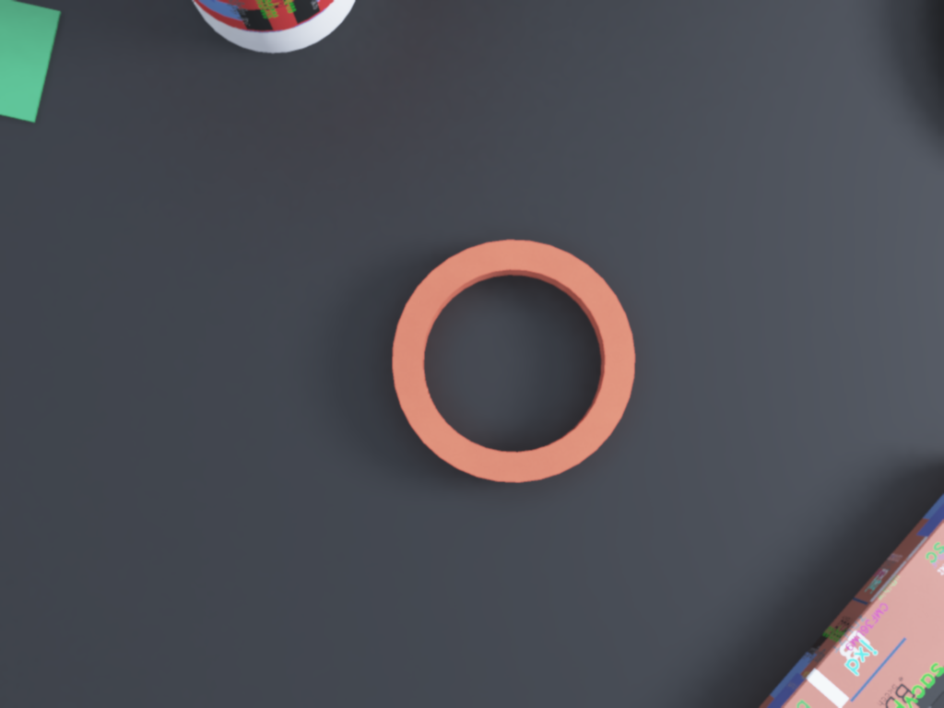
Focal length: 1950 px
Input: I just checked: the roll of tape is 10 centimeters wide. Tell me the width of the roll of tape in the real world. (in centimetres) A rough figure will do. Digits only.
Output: 10
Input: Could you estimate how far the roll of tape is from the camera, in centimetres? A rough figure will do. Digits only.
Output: 81
